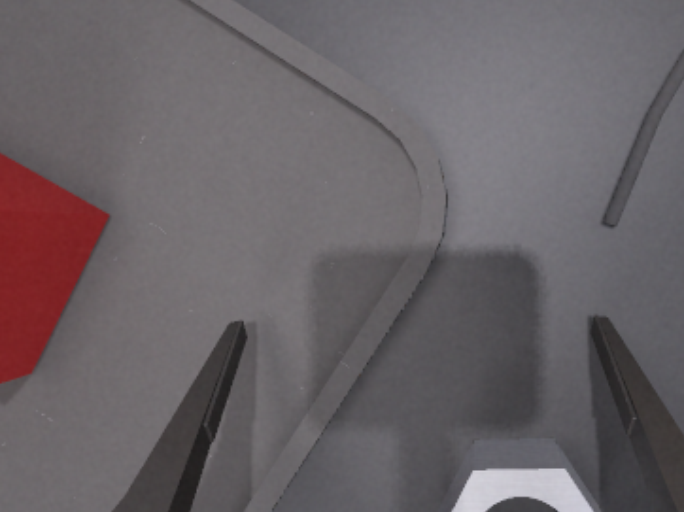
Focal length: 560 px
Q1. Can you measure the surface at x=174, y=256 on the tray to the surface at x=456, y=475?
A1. 0.103 meters

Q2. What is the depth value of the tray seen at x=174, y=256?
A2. 0.173 meters

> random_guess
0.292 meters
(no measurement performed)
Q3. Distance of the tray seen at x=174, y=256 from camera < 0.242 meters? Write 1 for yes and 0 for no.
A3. 1

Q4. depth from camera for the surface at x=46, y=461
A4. 0.186 meters

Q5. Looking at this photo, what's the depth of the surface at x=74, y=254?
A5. 0.172 meters

